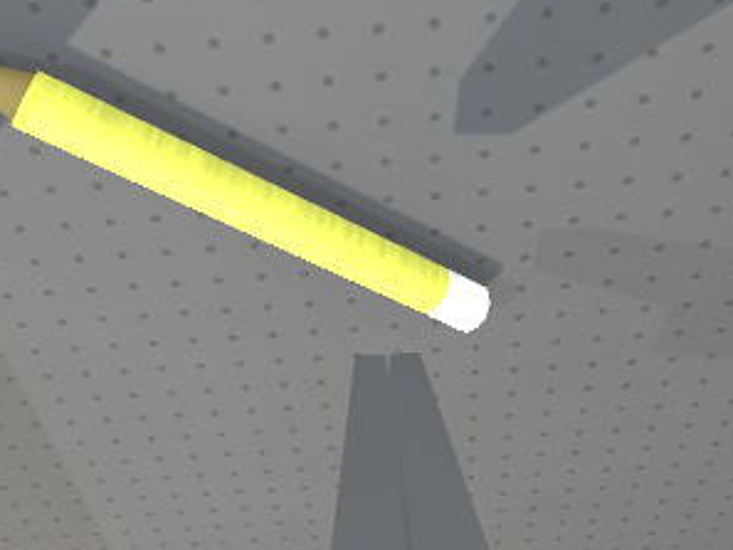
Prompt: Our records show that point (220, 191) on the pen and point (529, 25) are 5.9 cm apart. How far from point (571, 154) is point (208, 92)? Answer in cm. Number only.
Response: 6.7

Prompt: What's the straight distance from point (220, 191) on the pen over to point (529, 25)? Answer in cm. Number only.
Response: 5.9

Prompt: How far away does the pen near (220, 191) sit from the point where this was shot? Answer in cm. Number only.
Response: 13.5

